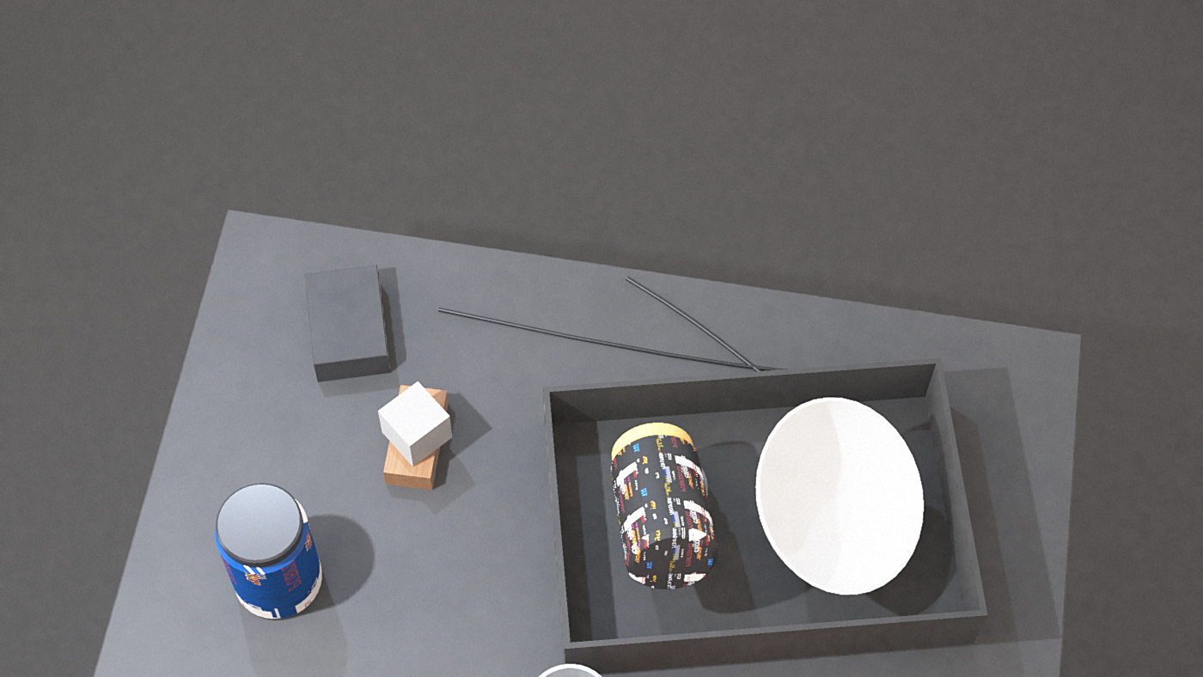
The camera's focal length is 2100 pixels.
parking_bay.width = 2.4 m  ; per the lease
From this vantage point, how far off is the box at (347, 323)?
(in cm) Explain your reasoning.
Actual size: about 7.2 cm
Edge pixels: (310, 327), (383, 319)
Size in pixels = sqrt((383 - 310)^2 + (327 - 319)^2) = 73 px
Depth = focal length * actual size / size in pixels = 2100 * 7.2 / 73 = 207.1 cm
